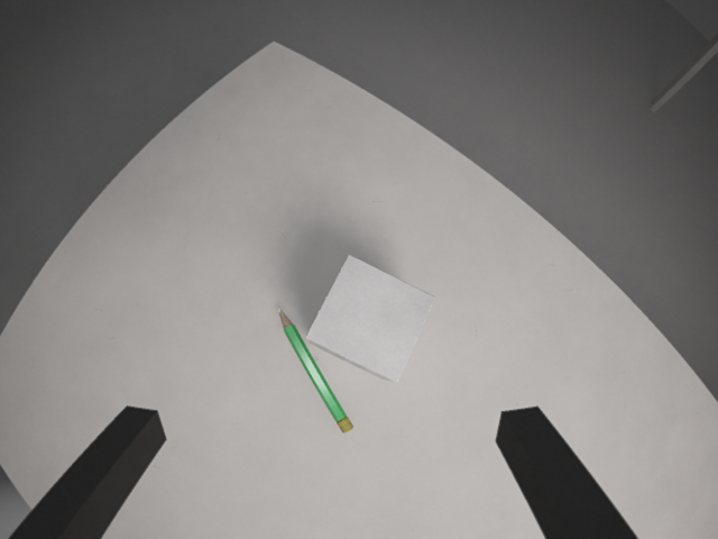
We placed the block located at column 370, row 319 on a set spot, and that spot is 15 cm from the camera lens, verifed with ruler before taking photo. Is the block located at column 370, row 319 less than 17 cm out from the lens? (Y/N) Y.
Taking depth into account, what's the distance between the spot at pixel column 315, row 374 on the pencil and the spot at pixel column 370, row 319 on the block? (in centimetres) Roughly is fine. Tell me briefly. 5 cm
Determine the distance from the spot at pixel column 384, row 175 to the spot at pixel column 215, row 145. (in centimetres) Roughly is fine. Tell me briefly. Straight line: 11 cm.
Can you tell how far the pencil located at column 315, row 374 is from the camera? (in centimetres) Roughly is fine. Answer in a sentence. That's 18 cm.
